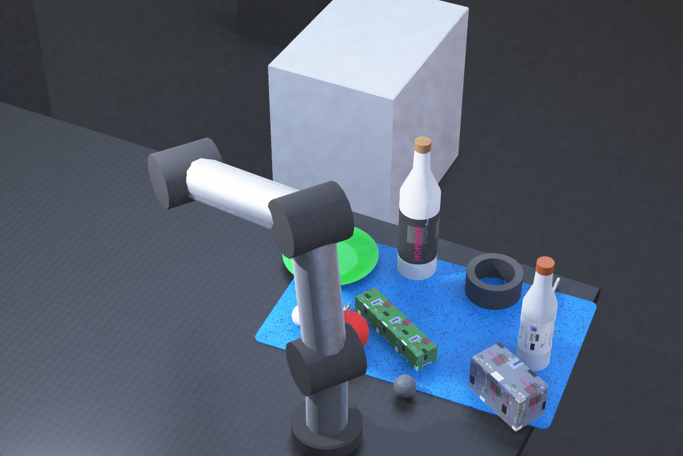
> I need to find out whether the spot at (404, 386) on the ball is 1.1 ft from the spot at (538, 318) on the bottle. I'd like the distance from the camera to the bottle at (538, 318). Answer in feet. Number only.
7.2
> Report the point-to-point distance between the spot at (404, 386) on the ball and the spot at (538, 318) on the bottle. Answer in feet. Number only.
0.8
